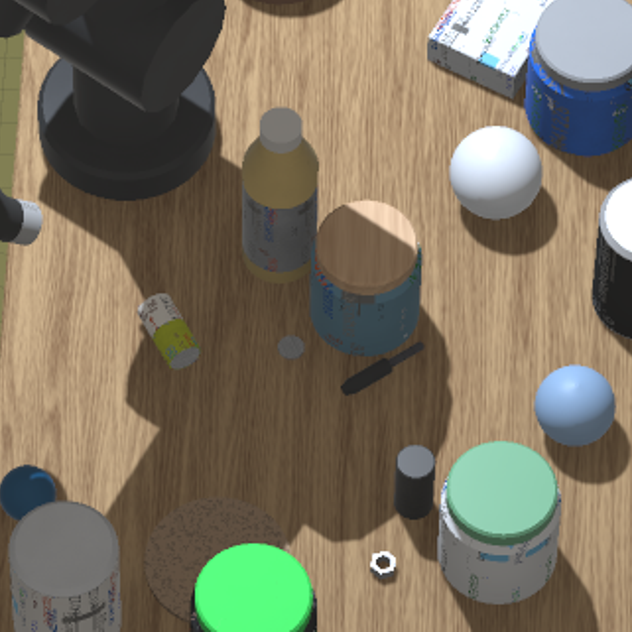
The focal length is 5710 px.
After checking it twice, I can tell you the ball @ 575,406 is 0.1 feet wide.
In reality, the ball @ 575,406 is 0.1 feet wide.
